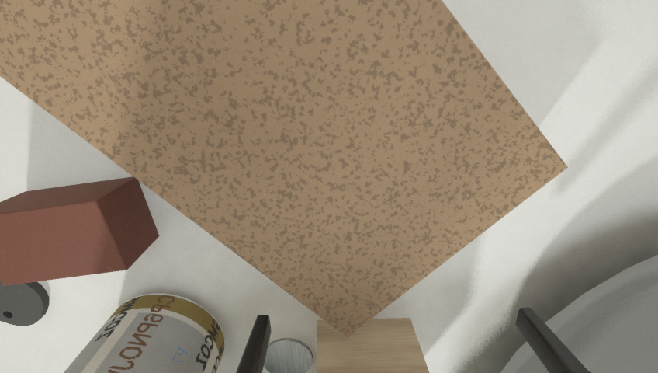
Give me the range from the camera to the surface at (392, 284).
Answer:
Somewhere near 114 mm.
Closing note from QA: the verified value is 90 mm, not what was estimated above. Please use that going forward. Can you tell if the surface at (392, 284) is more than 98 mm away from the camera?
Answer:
no
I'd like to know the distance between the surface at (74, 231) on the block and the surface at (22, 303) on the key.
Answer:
I get 58 mm.
